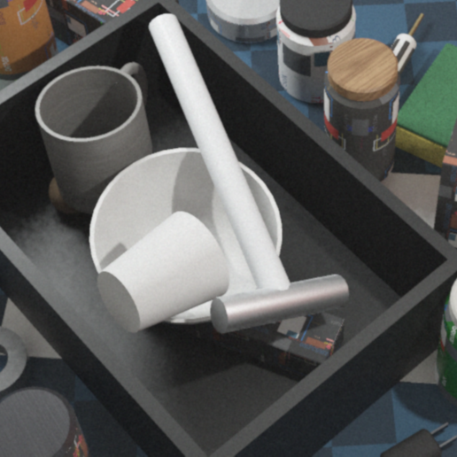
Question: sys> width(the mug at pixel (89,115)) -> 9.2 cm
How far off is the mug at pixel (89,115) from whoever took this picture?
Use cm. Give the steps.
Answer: True size: about 9.2 cm (from the question)
Endpoints: (45, 144), (148, 135)
Size in the image = sqrt((148 - 45)^2 + (144 - 135)^2) = 103 px
Focal length: about 1270 px
Distance from the camera = focal length * true size / size in the image = 1270 * 9.2 / 103 = 113.4 cm
